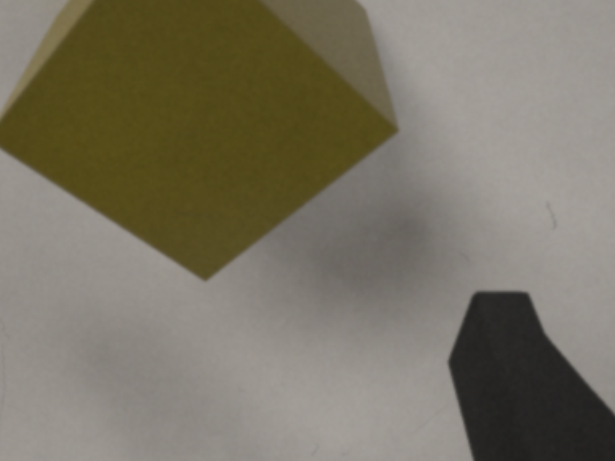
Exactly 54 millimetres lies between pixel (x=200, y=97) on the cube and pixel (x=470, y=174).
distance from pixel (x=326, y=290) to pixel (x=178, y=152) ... 59 millimetres
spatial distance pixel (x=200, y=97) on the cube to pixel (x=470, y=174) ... 54 millimetres
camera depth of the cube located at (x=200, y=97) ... 59 millimetres
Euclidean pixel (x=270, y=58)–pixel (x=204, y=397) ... 95 millimetres
